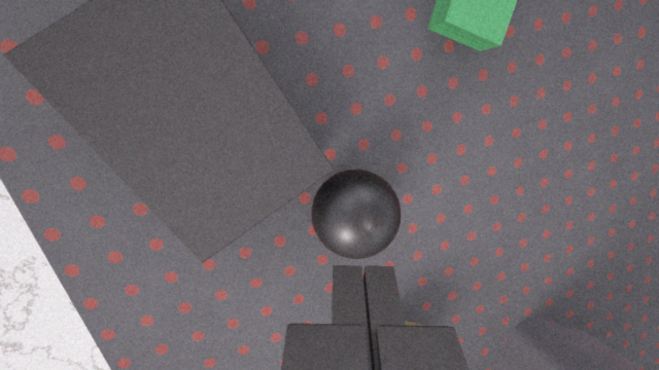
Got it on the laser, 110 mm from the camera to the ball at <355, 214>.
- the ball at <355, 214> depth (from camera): 110 mm
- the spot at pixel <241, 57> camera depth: 95 mm
